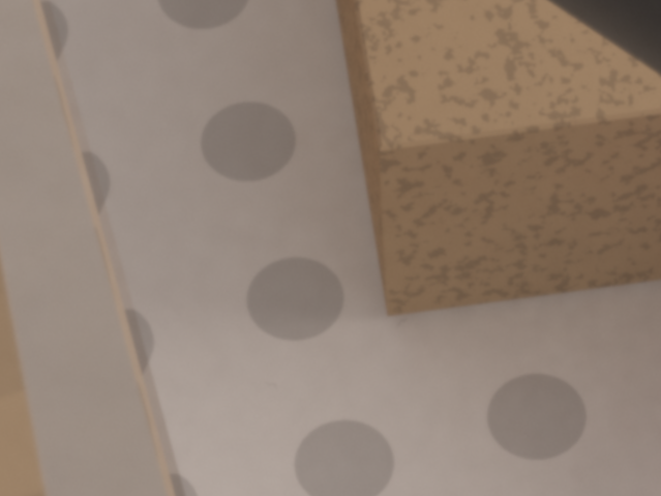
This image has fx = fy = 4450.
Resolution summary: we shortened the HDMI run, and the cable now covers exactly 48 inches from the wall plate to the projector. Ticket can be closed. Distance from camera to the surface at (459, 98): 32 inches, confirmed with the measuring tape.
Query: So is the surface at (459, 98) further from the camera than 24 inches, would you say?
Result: yes
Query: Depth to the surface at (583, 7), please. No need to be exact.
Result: approximately 13 inches
